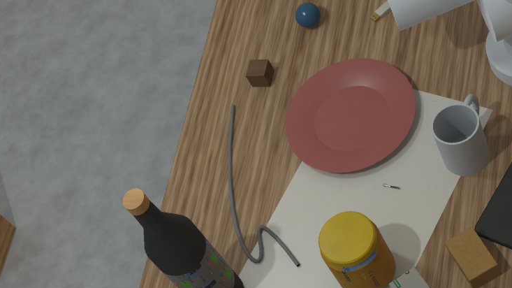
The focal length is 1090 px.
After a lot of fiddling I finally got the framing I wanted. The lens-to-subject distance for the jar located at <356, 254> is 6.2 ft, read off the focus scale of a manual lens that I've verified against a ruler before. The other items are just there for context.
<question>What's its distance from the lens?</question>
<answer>The depth is 6.2 ft.</answer>
